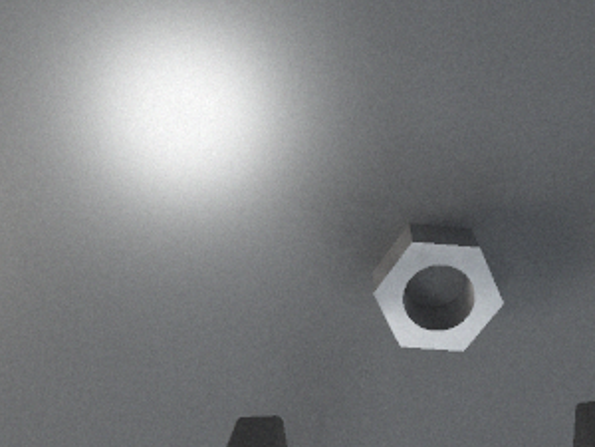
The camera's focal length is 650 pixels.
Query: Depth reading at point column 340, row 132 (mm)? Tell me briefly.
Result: Point column 340, row 132 sits about 220mm away.
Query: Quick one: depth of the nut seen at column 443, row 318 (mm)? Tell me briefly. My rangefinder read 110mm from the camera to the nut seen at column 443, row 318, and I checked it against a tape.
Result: It's 110mm, as stated.
